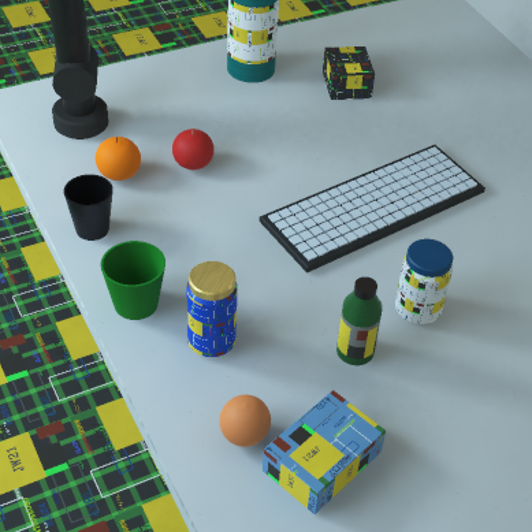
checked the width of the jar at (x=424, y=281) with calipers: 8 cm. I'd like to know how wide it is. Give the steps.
True size = 8.0 cm (from the question)
Answer: 8.0 cm
